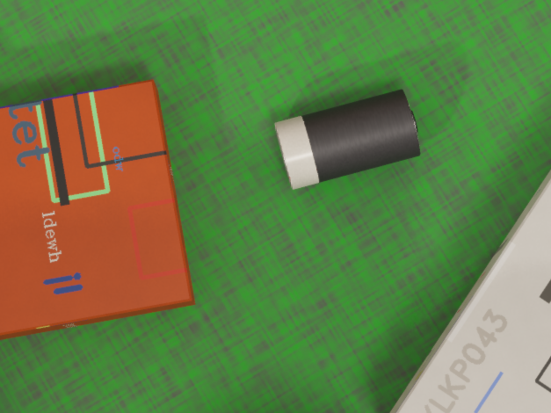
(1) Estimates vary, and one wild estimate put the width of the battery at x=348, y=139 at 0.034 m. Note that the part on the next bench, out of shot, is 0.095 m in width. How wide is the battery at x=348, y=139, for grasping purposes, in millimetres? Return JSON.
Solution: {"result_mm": 25}
